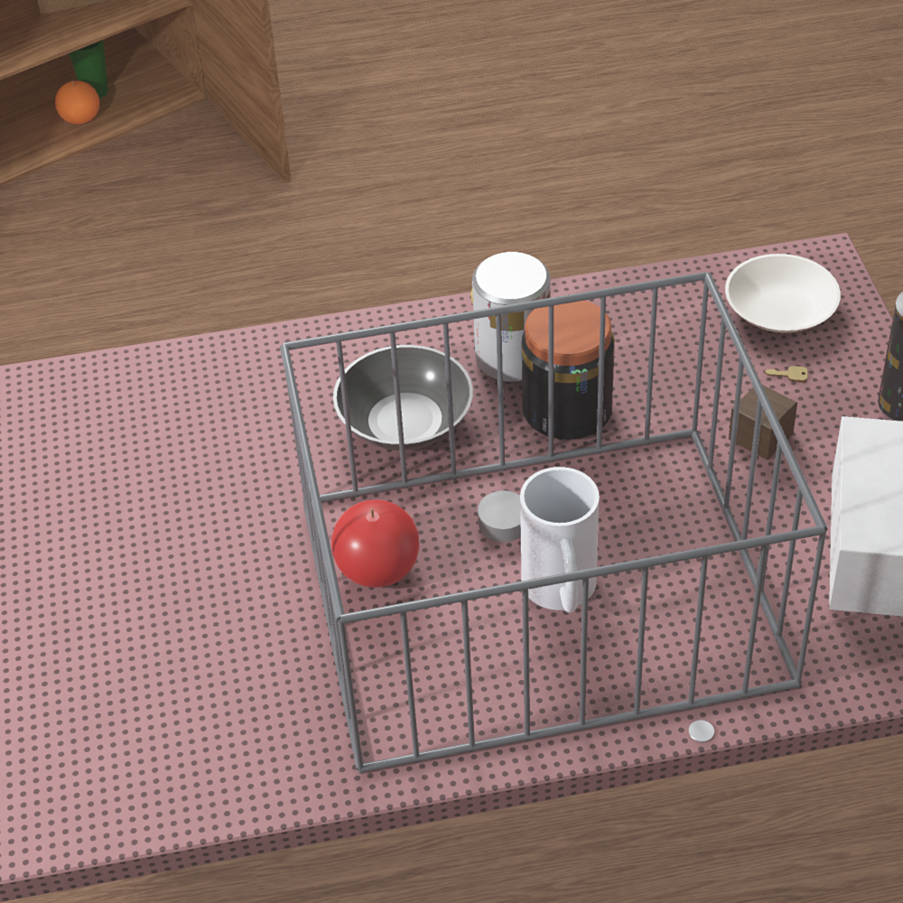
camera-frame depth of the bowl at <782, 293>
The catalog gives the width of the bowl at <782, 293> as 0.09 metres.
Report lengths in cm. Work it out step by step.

Physical span: about 9.0 cm (as stated)
Edges: (725, 288), (839, 298)
Span in pixels = sqrt((839 - 725)^2 + (298 - 288)^2) = 114 px
Focal length: about 1840 px
Distance from the camera = focal length * physical span / span in pixels = 1840 * 9.0 / 114 = 145.3 cm
